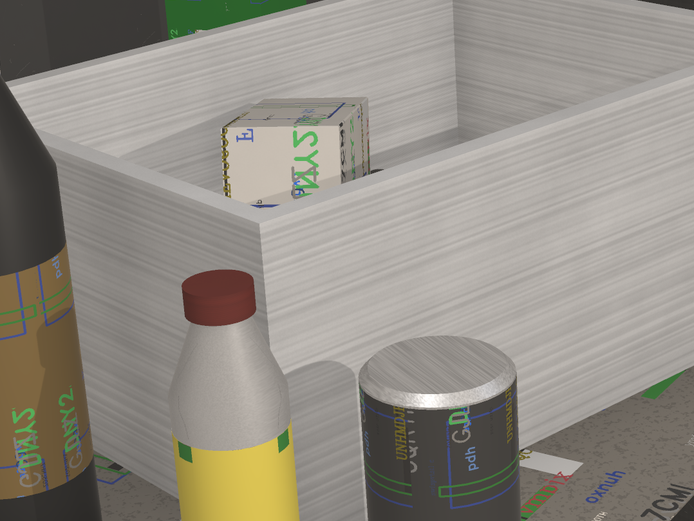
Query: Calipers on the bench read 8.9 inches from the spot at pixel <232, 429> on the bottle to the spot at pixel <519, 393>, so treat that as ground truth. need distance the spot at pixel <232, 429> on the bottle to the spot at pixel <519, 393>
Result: 8.9 inches
